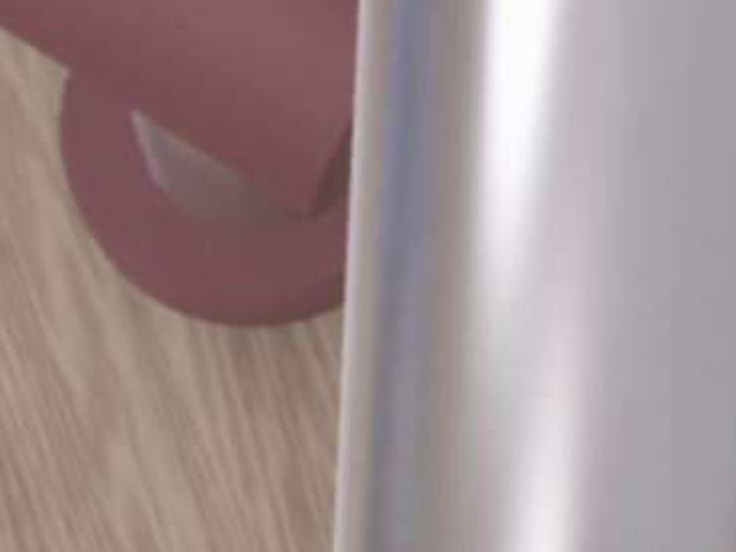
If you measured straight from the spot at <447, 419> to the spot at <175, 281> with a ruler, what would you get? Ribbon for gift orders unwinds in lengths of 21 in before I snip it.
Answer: 15.5 in
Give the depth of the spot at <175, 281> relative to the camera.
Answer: 24.3 in
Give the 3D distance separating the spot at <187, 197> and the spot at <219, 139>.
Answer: 5.3 in
